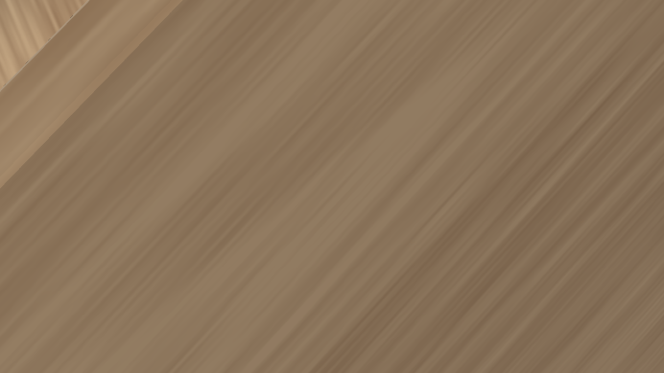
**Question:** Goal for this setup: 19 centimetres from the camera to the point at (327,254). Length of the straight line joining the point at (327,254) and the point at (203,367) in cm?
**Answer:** about 4 centimetres

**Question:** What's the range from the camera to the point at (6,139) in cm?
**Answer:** about 47 centimetres

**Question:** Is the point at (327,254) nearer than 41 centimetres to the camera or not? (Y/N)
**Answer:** N

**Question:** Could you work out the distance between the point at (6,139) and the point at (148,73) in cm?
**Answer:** about 3 centimetres

